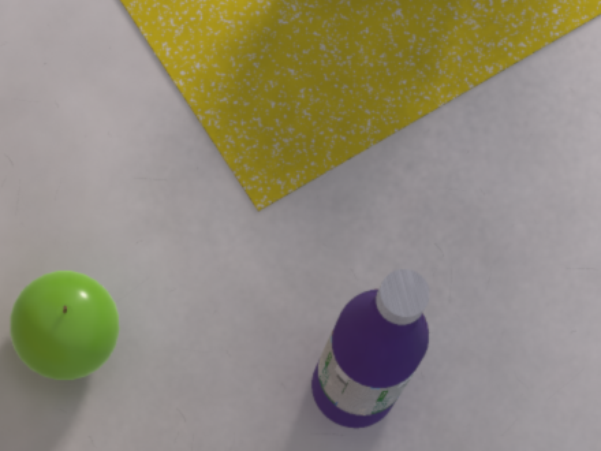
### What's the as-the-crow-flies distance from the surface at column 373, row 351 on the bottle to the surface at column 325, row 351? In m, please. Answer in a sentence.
In the real scene, the surface at column 373, row 351 on the bottle and the surface at column 325, row 351 are separated by 0.08 meters, point to point.

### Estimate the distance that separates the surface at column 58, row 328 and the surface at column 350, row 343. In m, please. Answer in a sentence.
Going straight from the surface at column 58, row 328 to the surface at column 350, row 343 covers 0.2 meters.

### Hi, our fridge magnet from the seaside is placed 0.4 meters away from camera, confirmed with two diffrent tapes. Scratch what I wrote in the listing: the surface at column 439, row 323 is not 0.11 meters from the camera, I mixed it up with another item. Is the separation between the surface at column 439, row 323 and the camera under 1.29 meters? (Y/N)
N.

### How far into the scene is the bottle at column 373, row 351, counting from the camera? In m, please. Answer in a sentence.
The camera is separated from the bottle at column 373, row 351 by 1.39 meters.

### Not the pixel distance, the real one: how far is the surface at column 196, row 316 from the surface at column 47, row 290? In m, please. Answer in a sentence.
The distance from the surface at column 196, row 316 to the surface at column 47, row 290 is 0.12 meters.

